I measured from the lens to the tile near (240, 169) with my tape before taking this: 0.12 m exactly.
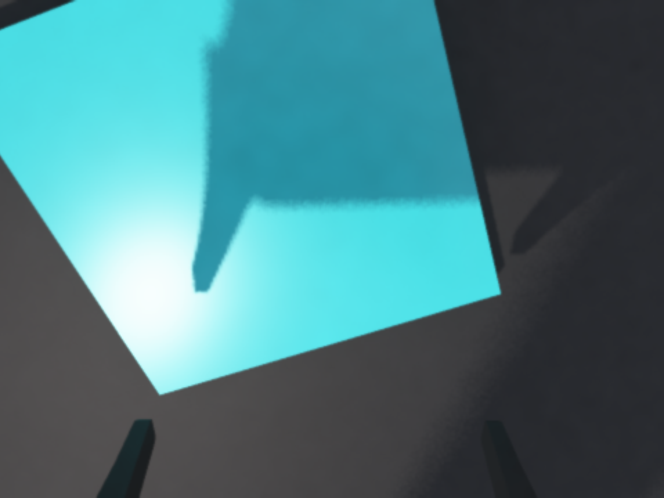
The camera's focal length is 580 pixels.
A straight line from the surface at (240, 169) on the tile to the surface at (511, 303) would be 0.077 m long.
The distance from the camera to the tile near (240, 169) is 0.12 m.
